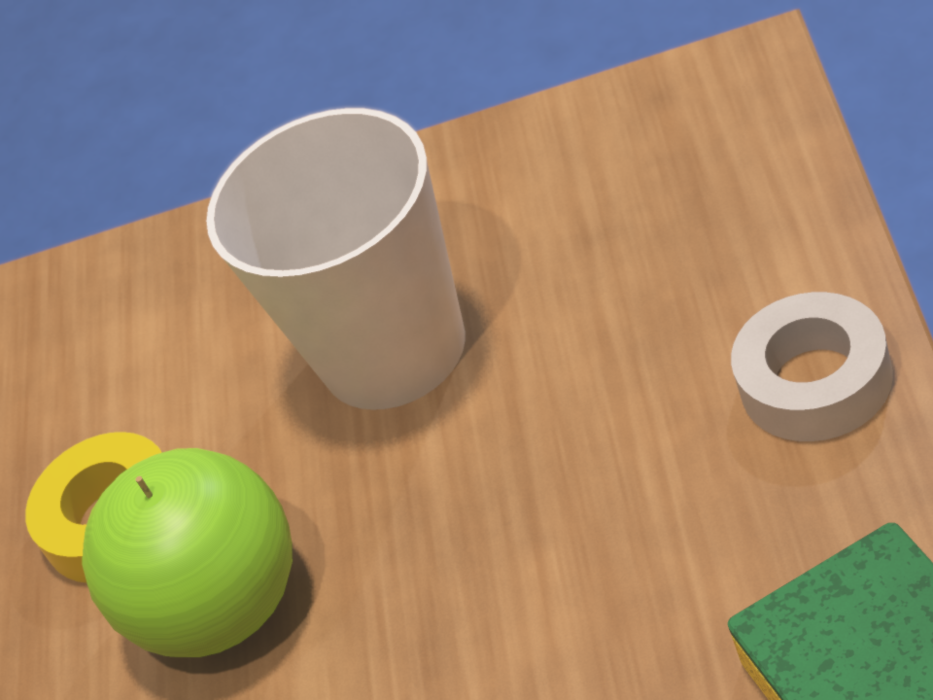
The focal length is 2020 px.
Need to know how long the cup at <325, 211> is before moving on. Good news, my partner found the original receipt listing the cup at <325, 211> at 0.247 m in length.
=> 0.247 m
